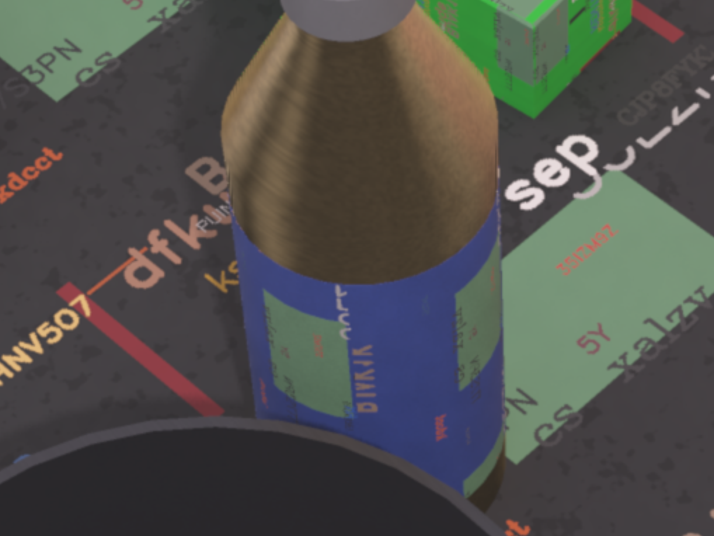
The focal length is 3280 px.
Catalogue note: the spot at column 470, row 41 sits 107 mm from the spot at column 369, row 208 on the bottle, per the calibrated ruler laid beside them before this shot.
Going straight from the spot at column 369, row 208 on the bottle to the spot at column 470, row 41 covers 107 mm.
